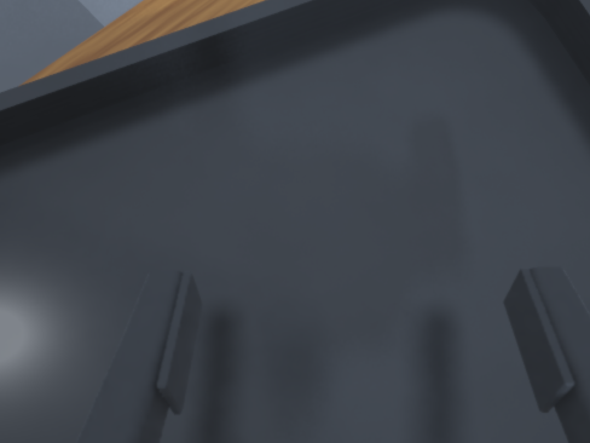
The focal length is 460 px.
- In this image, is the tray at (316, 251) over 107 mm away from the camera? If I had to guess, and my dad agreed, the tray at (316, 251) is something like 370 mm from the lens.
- Yes
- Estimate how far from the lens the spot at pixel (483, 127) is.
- Approximately 184 mm
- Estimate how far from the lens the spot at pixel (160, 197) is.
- Approximately 176 mm
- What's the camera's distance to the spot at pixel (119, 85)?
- Approximately 179 mm
